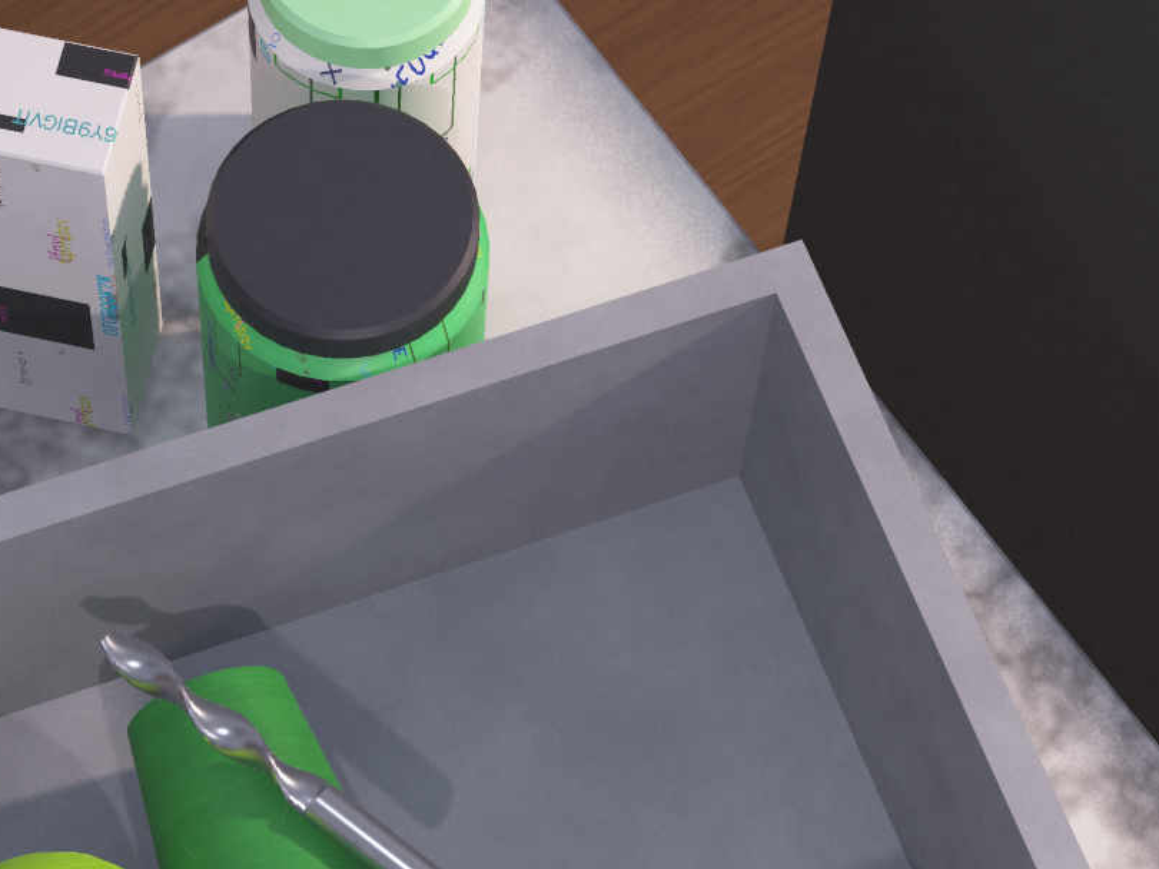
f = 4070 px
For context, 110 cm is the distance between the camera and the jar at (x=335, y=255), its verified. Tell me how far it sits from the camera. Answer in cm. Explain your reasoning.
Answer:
Distance = 110.0 cm (given)
There's nothing to calculate: the depth is 110.0 cm.
